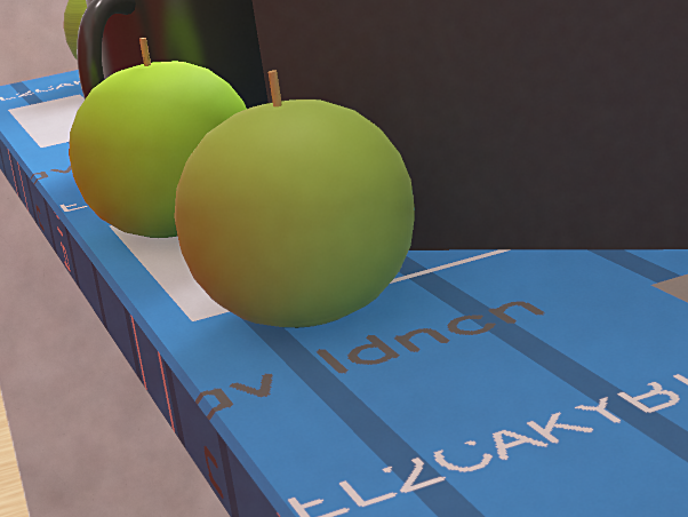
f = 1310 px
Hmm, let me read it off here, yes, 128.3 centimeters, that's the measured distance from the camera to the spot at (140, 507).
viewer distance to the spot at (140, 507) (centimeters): 128.3
